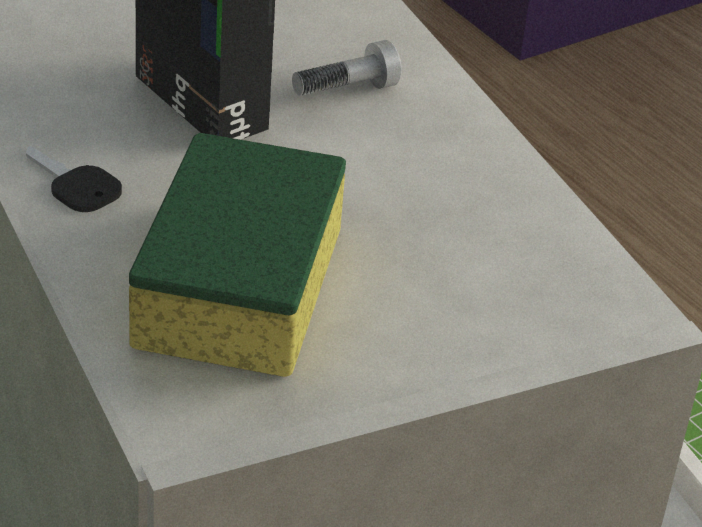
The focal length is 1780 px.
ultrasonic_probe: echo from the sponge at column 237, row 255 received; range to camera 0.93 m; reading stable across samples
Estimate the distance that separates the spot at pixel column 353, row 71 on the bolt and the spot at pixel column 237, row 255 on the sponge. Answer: 0.245 m
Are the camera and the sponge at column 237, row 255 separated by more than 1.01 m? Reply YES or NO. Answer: NO
